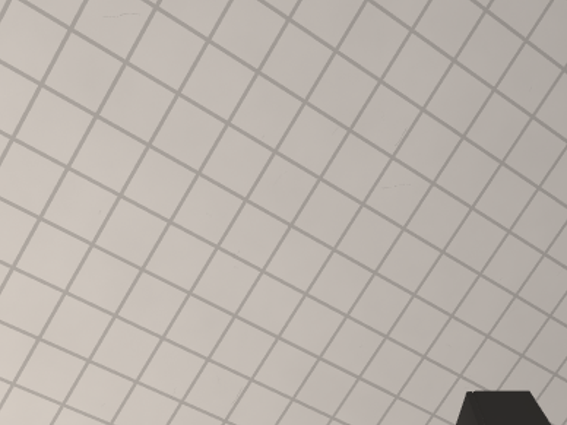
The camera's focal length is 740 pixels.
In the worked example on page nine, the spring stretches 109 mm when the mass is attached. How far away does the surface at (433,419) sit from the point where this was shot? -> 523 mm
